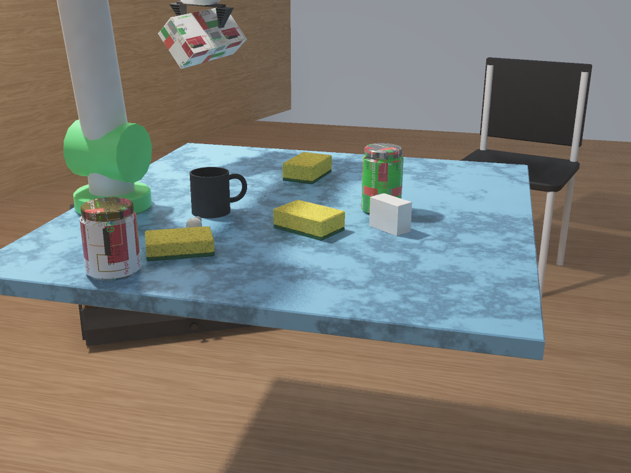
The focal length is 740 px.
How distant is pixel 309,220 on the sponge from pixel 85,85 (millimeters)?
460
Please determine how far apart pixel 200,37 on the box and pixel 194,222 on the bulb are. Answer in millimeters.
508
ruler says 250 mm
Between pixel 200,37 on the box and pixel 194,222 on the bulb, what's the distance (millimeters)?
250
